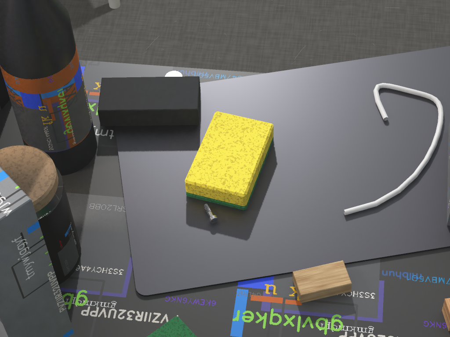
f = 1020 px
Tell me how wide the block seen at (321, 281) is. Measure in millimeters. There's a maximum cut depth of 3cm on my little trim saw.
About 31 millimeters.
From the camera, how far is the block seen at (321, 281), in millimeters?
About 969 millimeters.
